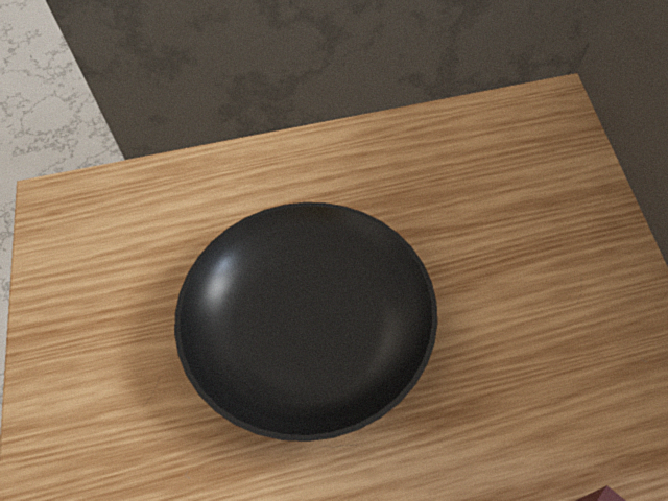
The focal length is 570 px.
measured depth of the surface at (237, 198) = 15.2 in
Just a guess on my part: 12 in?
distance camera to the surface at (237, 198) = 15.2 in
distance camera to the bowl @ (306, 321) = 13.1 in
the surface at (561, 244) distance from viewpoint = 14.2 in
